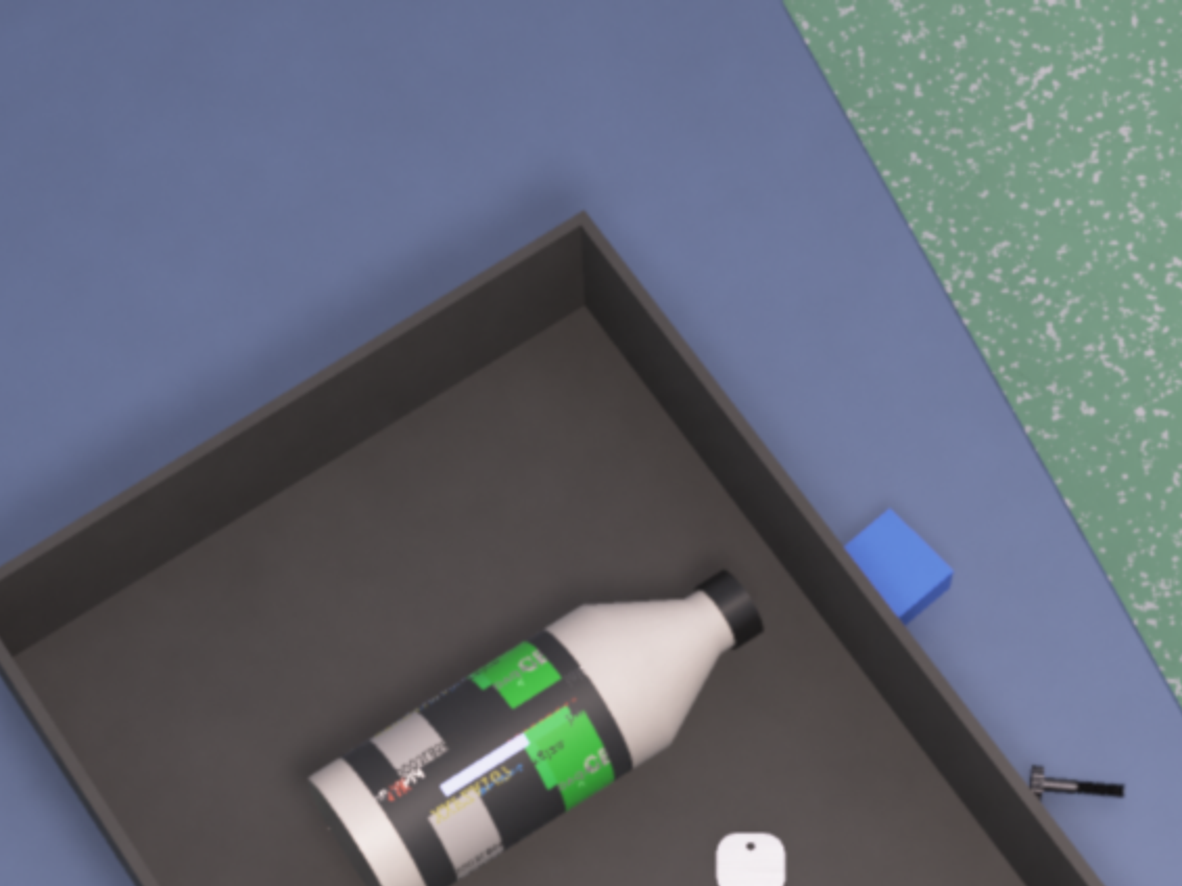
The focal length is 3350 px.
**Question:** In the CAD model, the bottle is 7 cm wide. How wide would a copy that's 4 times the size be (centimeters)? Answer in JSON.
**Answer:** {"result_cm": 28}

